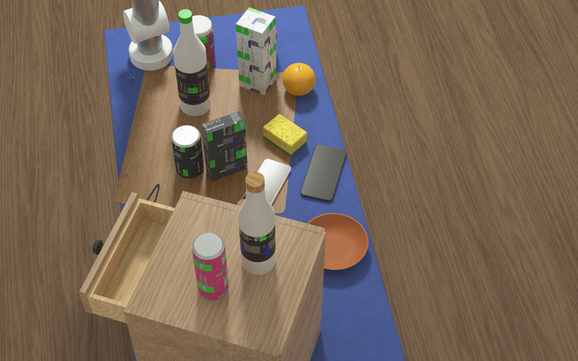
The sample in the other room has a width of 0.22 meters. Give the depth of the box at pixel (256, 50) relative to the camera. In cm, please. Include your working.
Actual span ≈ 9.3 cm
Edge pixels: (237, 51), (275, 51)
Apparent span = 275 - 237 = 38 px
Focal length ≈ 960 px
Distance = focal length × actual span / apparent span = 960 × 9.3 / 38 = 234.9 cm
